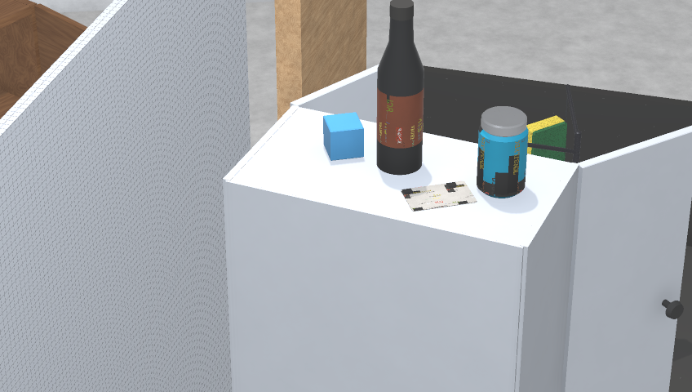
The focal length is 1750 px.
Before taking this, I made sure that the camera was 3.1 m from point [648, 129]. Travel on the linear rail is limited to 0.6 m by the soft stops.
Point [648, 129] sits 3.1 m from the camera.
